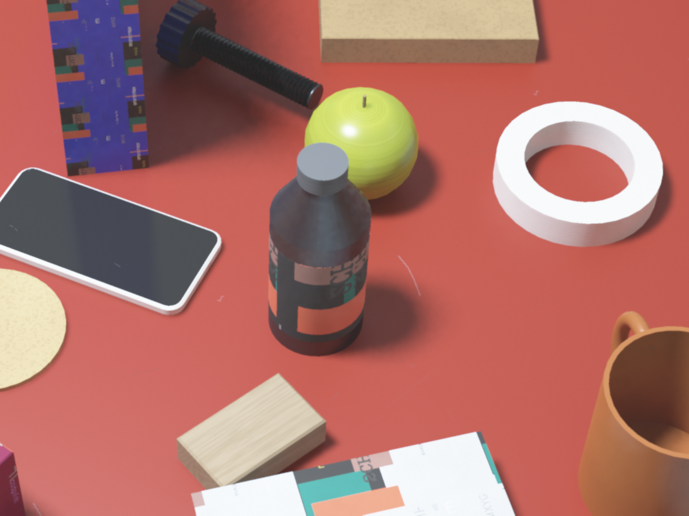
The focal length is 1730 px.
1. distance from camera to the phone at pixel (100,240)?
about 113.9 cm
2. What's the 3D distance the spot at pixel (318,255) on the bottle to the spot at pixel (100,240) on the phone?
about 18.9 cm
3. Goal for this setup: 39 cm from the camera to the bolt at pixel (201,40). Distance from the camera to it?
about 123.4 cm
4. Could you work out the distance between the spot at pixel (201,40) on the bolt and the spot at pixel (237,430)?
about 33.2 cm
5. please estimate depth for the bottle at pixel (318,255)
about 102 cm
